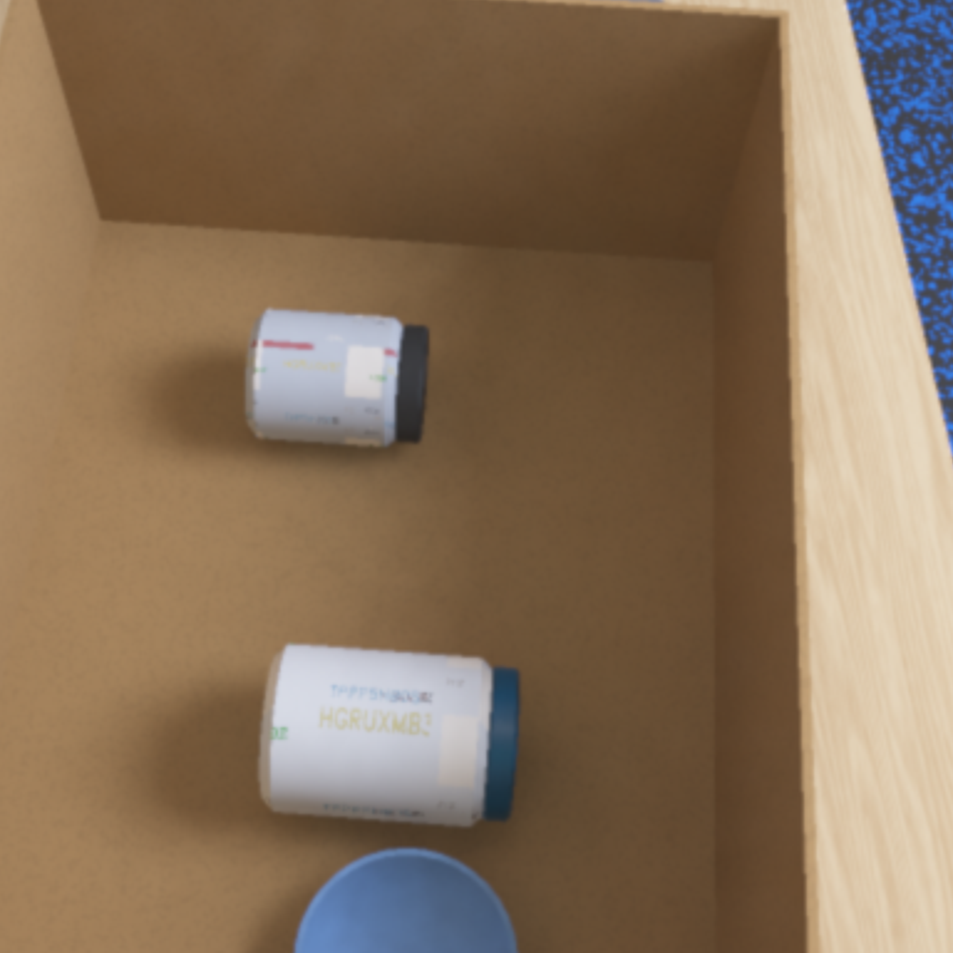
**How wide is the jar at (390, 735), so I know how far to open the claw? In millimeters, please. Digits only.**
81

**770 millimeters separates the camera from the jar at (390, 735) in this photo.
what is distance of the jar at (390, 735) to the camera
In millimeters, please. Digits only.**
770

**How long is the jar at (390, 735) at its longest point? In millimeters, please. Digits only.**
121

